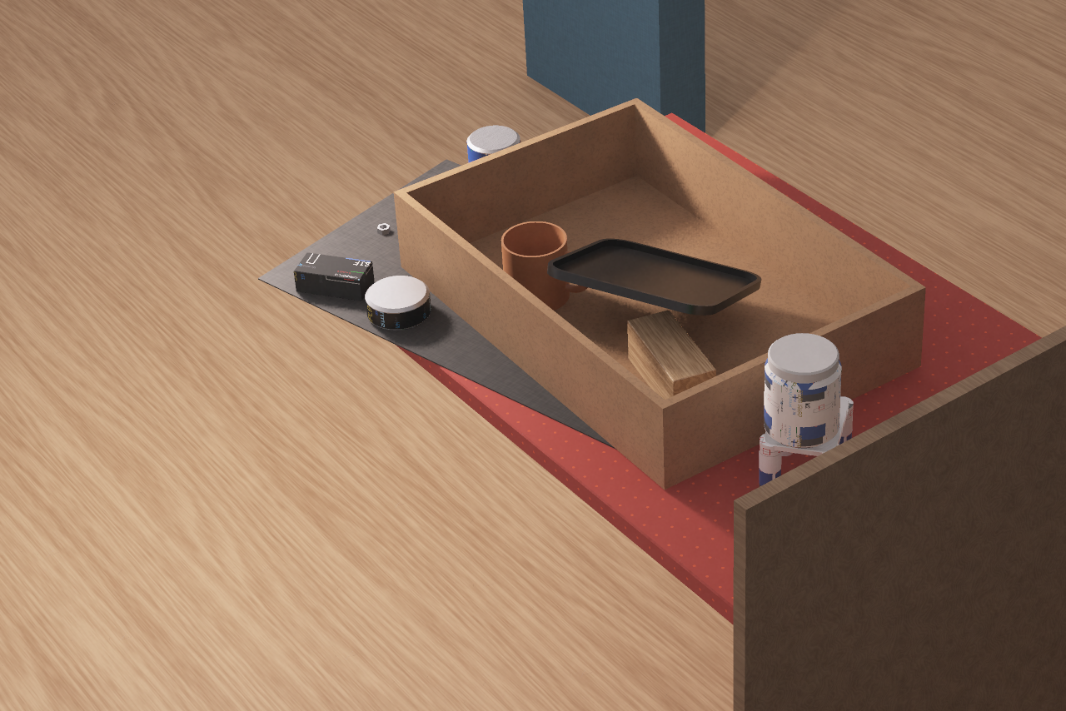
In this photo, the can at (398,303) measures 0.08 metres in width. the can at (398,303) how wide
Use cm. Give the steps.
Real size = 8.0 cm (given)
No estimate is needed, so the answer is 8.0 cm.
